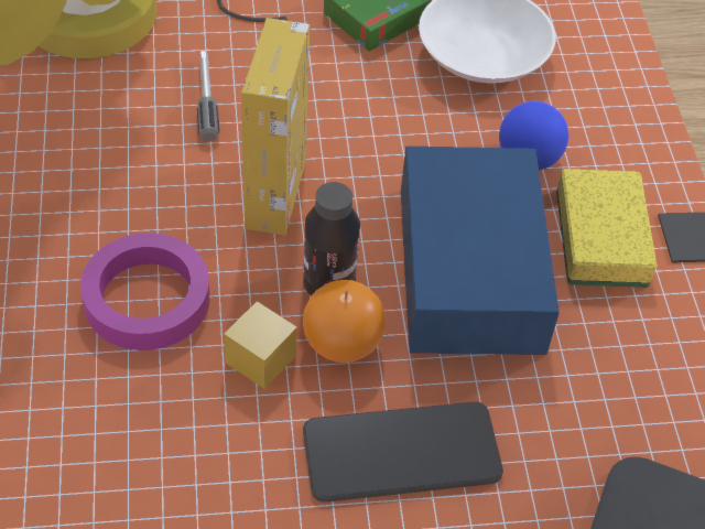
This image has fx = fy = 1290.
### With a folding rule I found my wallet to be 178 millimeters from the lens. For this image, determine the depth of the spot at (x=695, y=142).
2134 millimeters.

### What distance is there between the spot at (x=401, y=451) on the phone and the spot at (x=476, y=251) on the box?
180 millimeters.

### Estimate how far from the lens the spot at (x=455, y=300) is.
1038 millimeters.

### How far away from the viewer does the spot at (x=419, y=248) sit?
1070 millimeters.

